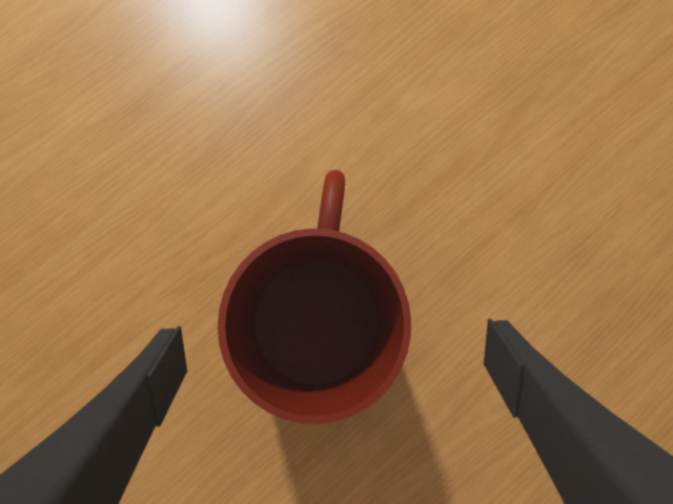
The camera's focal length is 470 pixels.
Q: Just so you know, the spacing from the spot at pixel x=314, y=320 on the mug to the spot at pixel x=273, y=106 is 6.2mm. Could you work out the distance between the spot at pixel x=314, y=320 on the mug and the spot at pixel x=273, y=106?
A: That 6.2mm doesn't fit this picture. I'd estimate 135mm.
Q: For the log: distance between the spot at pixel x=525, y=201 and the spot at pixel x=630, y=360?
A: That's roughly 113mm.
